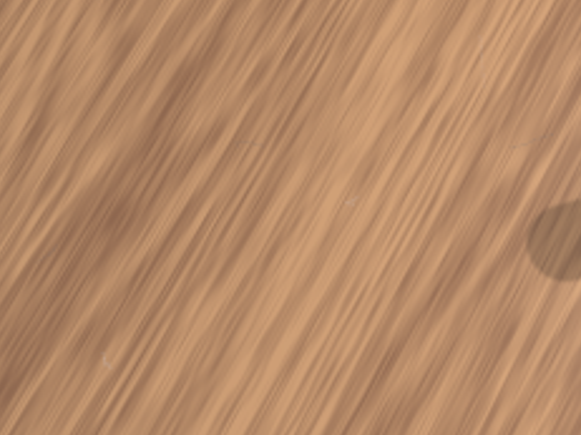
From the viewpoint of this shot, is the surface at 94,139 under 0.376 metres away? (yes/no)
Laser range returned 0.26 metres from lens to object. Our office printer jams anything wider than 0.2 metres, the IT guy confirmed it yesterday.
Yes
